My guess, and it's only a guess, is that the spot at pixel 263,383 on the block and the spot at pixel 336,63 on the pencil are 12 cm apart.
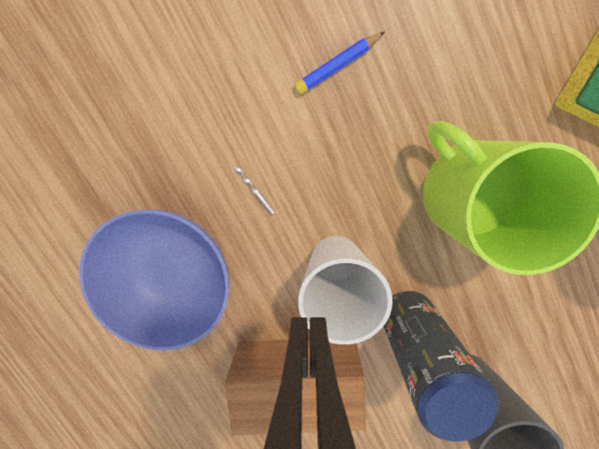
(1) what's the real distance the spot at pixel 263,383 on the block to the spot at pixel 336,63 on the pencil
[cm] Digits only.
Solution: 27.8
